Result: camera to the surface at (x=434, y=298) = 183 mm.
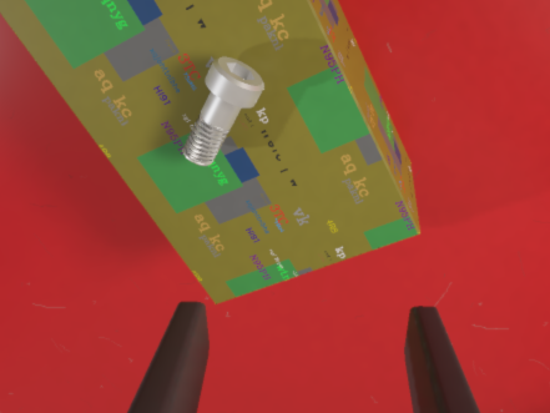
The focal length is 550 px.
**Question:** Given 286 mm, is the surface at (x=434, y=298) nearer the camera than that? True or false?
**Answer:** True

